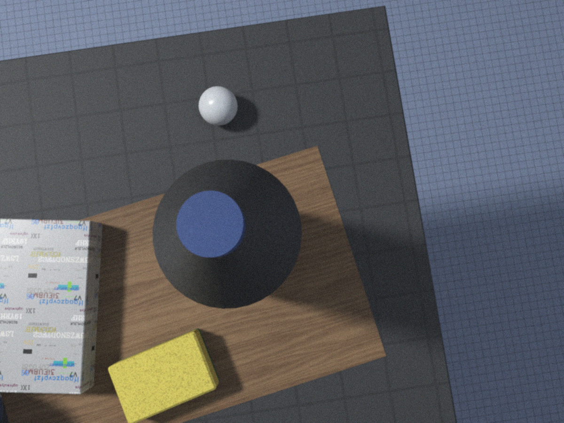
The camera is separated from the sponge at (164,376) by 514 millimetres.
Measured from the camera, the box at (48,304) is 515 millimetres away.
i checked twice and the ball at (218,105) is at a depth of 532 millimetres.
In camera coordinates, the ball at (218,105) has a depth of 532 millimetres.
